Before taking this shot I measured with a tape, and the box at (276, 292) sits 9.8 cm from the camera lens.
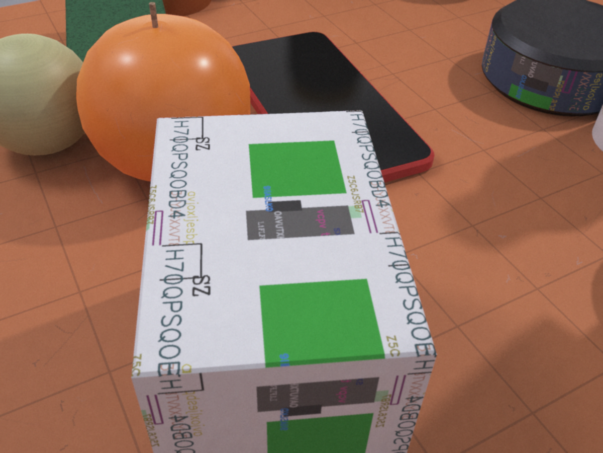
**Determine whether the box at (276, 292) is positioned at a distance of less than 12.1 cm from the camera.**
yes

